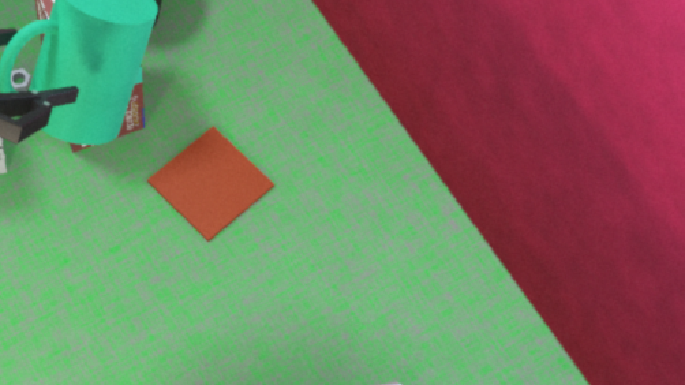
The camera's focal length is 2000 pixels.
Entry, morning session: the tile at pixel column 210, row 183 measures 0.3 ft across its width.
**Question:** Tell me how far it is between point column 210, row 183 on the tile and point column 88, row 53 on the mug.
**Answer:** Straight line: 1.5 ft.

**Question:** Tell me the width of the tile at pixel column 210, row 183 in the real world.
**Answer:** According to the information above, 0.3 ft.

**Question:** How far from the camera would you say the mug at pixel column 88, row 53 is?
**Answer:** The camera is 5.4 ft from the mug at pixel column 88, row 53.

